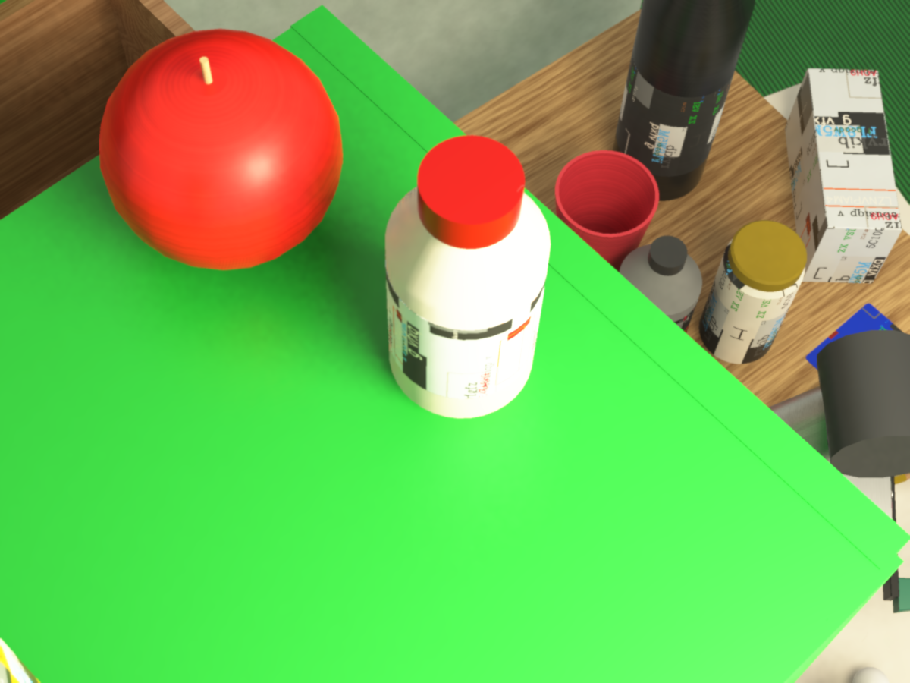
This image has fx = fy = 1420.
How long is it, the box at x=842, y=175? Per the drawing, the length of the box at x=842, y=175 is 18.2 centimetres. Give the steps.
True size ≈ 18.2 cm (your figure)
There's nothing to calculate: the length is 18.2 cm.
